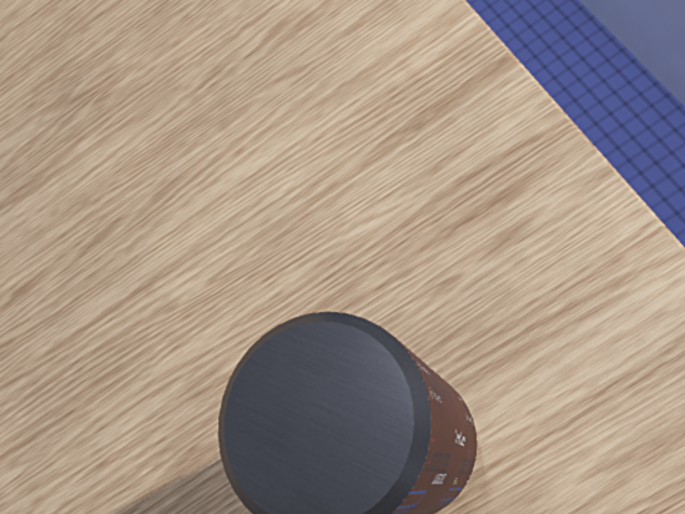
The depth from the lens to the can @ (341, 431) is 187 mm.
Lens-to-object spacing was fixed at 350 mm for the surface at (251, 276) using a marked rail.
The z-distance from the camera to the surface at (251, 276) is 350 mm.
